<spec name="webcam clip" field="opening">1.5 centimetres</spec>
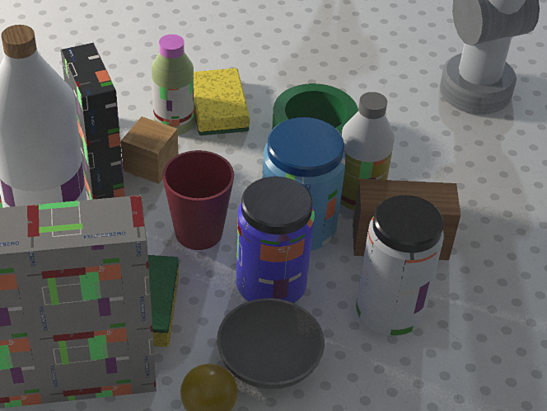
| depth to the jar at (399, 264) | 101.9 centimetres. |
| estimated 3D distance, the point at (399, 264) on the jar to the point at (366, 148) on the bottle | 17.6 centimetres. |
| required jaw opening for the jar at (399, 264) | 7.2 centimetres. |
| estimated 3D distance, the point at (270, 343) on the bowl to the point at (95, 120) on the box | 30.5 centimetres. |
